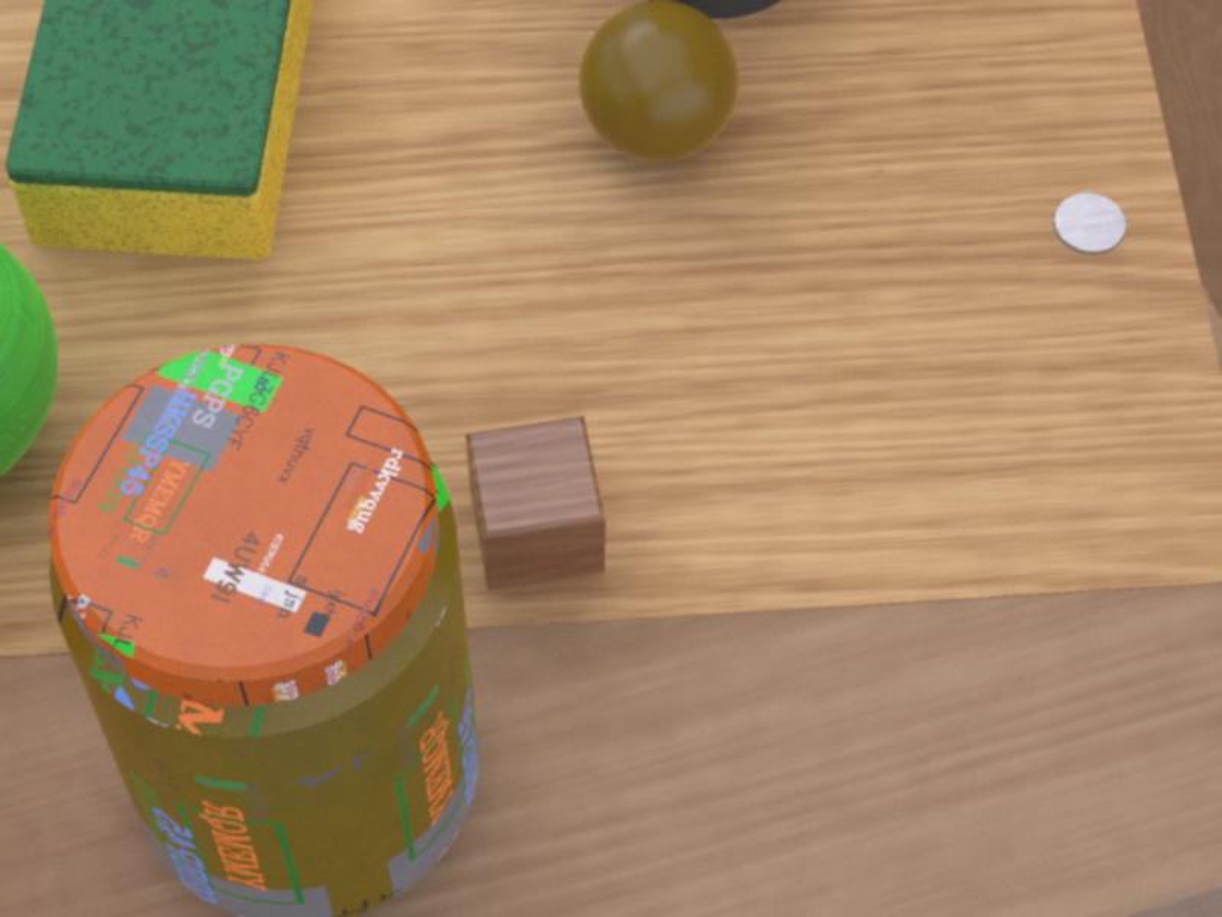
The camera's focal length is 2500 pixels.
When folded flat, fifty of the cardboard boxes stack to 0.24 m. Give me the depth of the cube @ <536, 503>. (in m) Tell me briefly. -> 0.594 m or so.
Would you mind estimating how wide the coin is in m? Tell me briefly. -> It measures about 0.019 m.
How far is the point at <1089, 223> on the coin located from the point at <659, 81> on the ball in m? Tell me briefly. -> 0.123 m
